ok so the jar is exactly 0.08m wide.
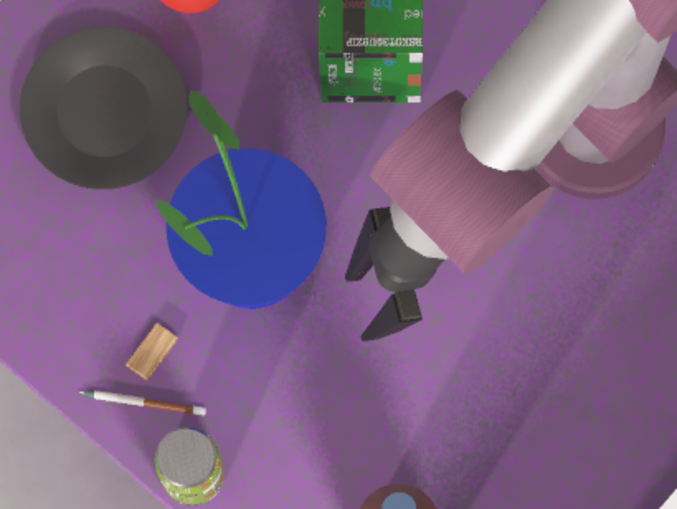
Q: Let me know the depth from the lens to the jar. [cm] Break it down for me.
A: Real size: about 8.0 cm, as given
Opposite edges: (161, 480), (218, 451)
Size in the image = sqrt((218 - 161)^2 + (480 - 451)^2) = 64 px
Focal length: about 3270 px
Depth = focal length * real size / size in the image = 3270 * 8.0 / 64 = 408.8 cm
